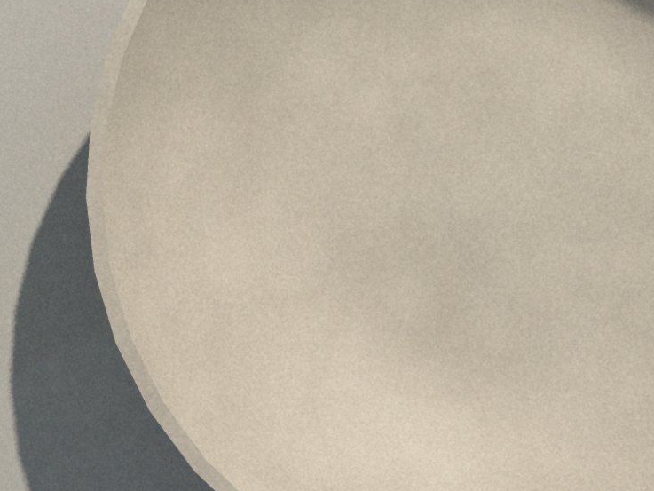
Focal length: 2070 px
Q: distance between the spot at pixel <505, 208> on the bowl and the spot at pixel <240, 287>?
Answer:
The direct distance between the spot at pixel <505, 208> on the bowl and the spot at pixel <240, 287> works out to 5.6 cm.
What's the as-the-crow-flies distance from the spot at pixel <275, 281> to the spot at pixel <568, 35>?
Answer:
A string stretched from the spot at pixel <275, 281> to the spot at pixel <568, 35> would measure 7.8 cm.
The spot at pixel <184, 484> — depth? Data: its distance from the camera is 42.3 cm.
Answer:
Seen from the camera, the spot at pixel <184, 484> lies at a depth of 42.3 cm.
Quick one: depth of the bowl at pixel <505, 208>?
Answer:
The bowl at pixel <505, 208> is at a depth of 42.1 cm.
